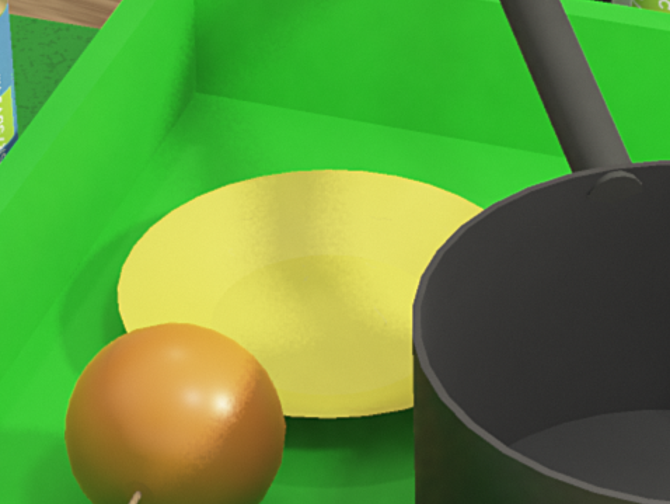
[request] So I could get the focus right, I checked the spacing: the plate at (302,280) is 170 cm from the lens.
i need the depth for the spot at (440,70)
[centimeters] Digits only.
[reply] 180
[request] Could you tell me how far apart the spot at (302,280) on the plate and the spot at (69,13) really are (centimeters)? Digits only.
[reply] 237.6
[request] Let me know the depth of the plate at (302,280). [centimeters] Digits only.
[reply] 170
